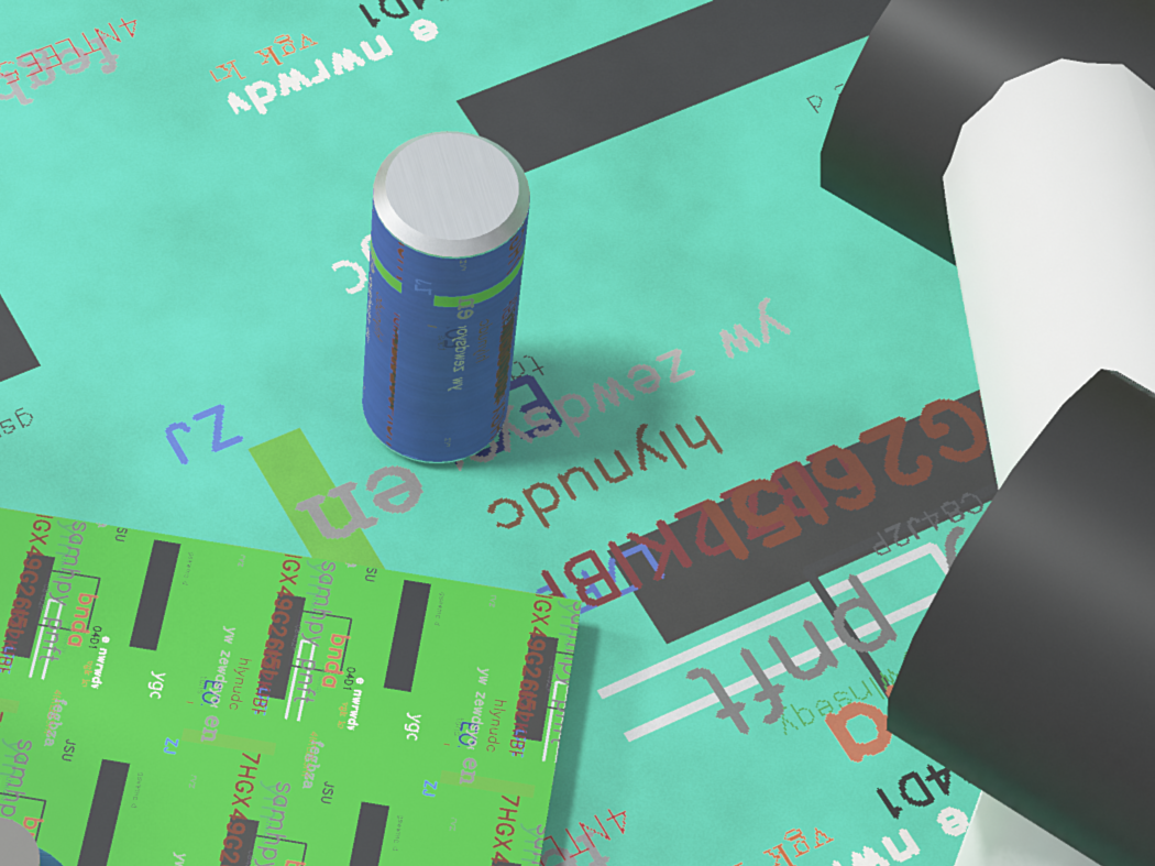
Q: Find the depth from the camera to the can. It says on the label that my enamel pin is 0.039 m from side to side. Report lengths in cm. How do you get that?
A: True span: about 5.2 cm
Edges: (368, 292), (518, 301)
Apparent span = sqrt((518 - 368)^2 + (301 - 292)^2) = 150 px
Focal length: about 3870 px
Depth = focal length * true span / apparent span = 3870 * 5.2 / 150 = 134.2 cm
